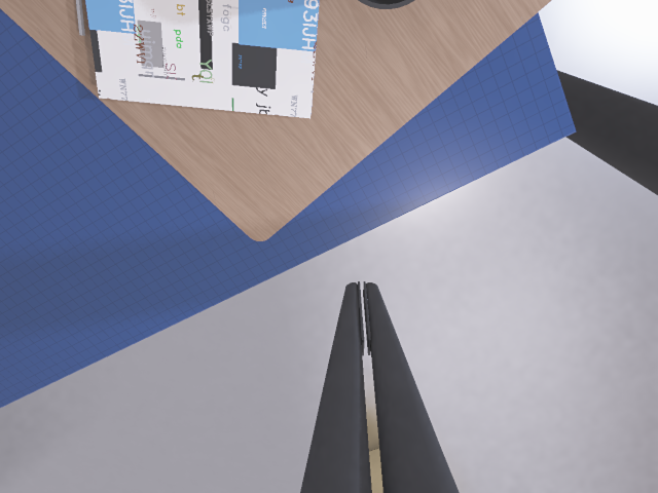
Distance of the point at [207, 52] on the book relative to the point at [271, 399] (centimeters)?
approximately 131.3 cm
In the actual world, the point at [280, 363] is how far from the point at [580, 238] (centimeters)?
approximately 92.9 cm
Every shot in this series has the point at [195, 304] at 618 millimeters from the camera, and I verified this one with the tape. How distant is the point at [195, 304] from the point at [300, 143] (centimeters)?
approximately 25.9 cm
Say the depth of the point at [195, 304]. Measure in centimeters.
61.8 cm
